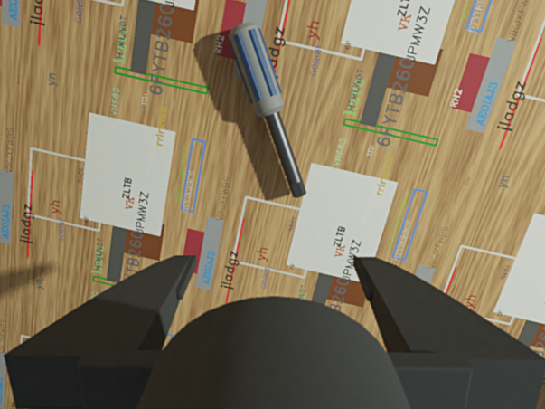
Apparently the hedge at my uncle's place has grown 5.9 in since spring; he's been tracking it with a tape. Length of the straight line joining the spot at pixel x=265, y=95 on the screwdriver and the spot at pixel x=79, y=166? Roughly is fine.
6 in or so.
